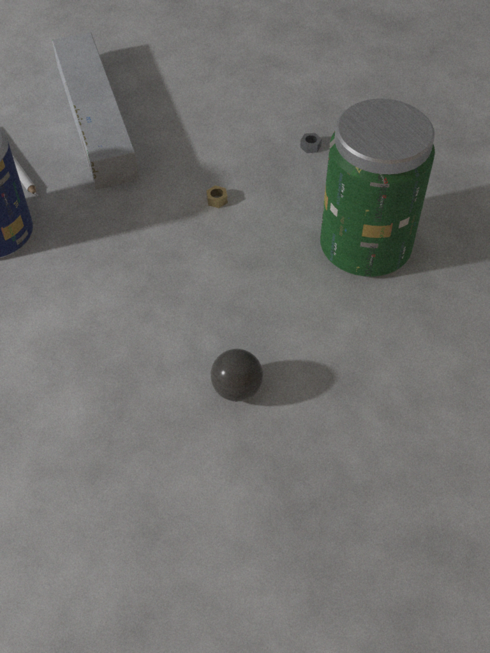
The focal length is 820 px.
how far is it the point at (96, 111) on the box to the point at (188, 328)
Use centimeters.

27.1

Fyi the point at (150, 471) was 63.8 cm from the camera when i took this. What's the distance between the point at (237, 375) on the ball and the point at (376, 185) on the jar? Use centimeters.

18.8

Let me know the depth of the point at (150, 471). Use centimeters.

63.8

